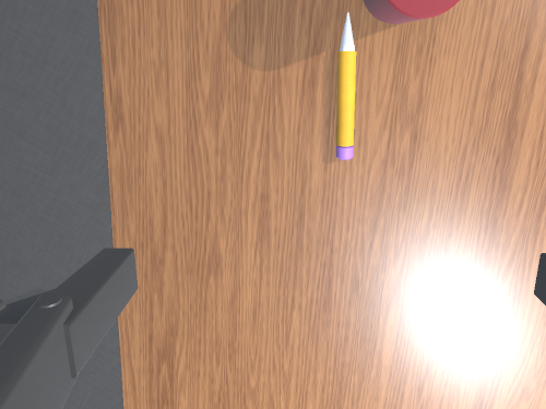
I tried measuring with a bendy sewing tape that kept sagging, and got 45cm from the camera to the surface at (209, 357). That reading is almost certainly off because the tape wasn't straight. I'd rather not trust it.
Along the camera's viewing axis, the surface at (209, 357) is 35cm out.
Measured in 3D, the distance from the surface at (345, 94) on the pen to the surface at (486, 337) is 21cm.
